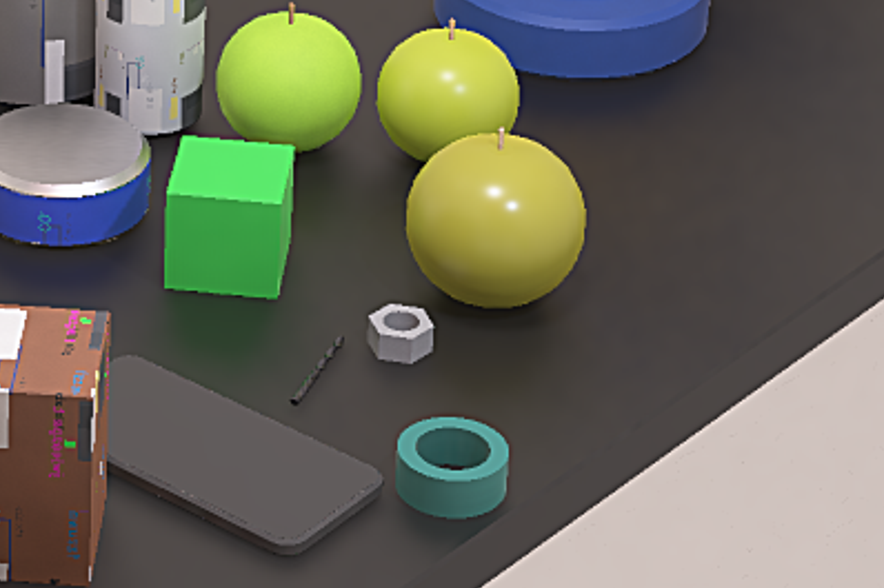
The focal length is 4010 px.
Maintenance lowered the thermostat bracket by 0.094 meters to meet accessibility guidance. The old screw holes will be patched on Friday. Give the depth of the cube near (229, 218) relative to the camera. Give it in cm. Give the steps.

Physical size ≈ 5.6 cm
Edge pixels: (167, 211), (289, 223)
Size in pixels = √((289 − 167)² + (223 − 211)²) = 123 px
Distance = focal length × physical size / size in pixels = 4010 × 5.6 / 123 = 182.6 cm
